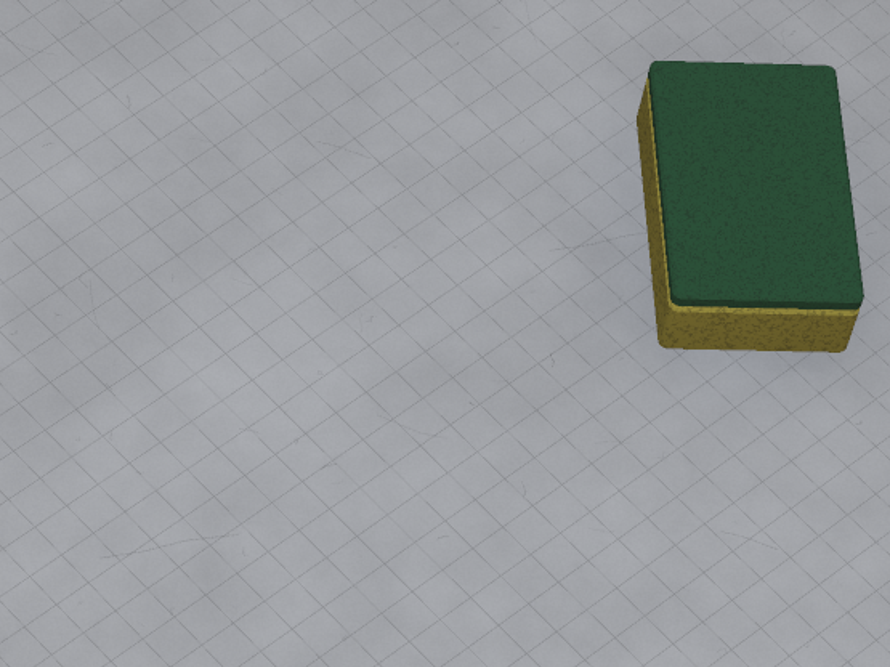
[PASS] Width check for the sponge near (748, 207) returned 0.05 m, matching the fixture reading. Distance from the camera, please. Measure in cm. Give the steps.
Physical size = 5.0 cm (from the question)
Endpoints: (647, 216), (850, 196)
Size in the image = sqrt((850 - 647)^2 + (216 - 196)^2) = 204 px
Focal length ≈ 4890 px
Depth = focal length * physical size / size in the image = 4890 * 5.0 / 204 = 119.9 cm
